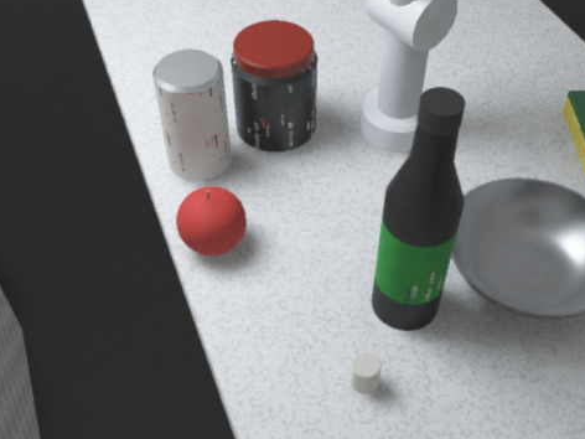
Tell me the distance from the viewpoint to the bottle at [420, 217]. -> 53.5 cm
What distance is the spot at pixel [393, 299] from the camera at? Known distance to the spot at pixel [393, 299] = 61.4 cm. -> 61.4 cm
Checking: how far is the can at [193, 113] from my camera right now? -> 69.2 cm
